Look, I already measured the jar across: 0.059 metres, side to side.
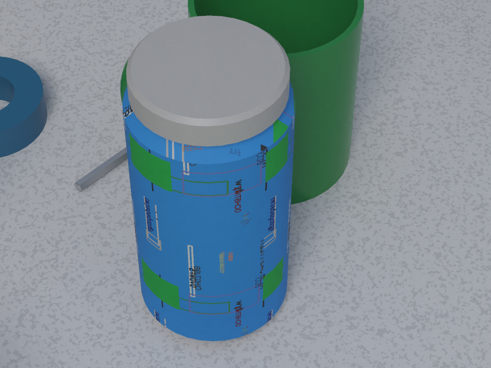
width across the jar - 0.059 metres.
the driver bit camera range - 0.534 metres.
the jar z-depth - 0.397 metres.
